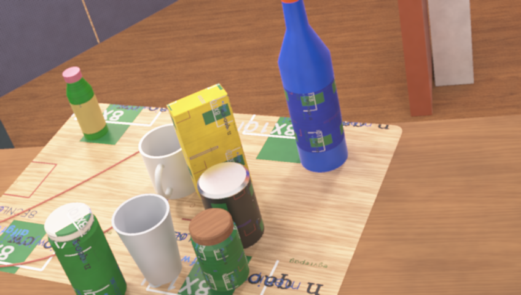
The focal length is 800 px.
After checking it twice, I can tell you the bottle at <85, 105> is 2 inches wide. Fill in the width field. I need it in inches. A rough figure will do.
2 inches
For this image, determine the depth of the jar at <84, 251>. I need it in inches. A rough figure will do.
46 inches
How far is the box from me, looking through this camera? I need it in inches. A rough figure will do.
52 inches
